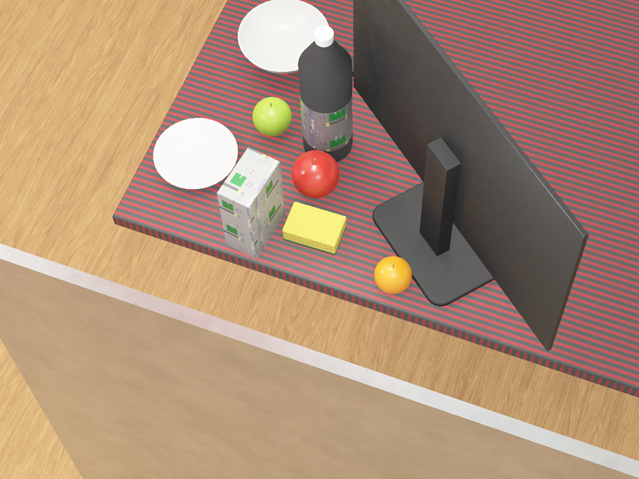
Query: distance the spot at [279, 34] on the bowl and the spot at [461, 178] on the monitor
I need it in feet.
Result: 2
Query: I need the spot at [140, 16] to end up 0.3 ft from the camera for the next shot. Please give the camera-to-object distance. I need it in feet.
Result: 11.6
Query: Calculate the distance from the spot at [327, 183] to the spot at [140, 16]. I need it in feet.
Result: 5.2
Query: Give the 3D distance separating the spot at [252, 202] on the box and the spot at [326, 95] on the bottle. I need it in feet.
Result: 0.7
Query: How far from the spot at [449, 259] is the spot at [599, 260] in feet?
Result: 0.8
